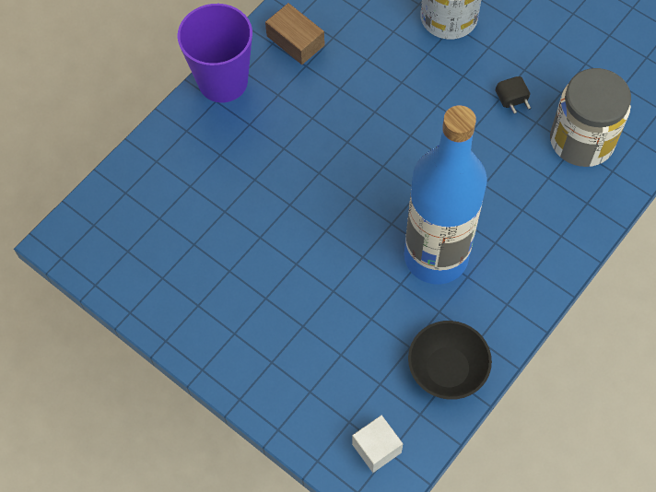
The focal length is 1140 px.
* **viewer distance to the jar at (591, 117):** 1.294 m
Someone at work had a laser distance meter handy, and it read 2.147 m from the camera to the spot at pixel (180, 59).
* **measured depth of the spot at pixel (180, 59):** 2.147 m
